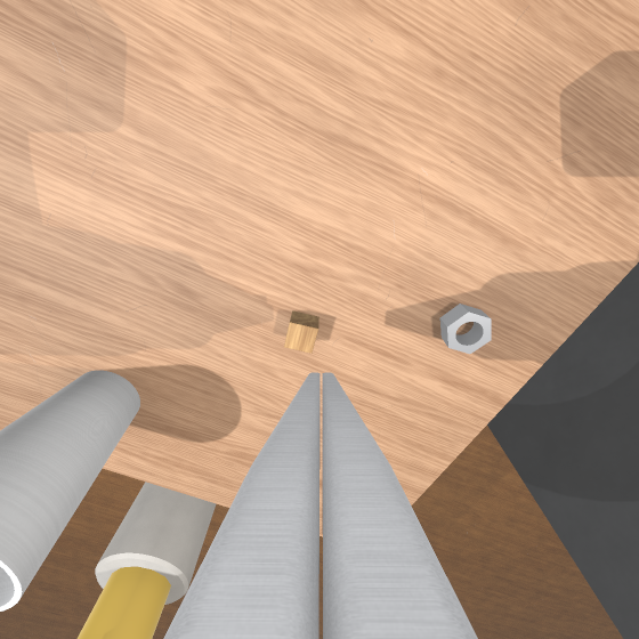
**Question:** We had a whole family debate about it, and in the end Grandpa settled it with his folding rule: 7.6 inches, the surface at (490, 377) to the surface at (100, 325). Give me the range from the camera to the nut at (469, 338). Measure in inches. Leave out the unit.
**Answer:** 5.7

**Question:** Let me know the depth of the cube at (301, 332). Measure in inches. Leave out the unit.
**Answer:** 5.3

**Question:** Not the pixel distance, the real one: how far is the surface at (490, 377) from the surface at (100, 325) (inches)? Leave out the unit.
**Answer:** 7.6

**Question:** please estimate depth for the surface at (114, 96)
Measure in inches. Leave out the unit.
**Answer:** 4.4

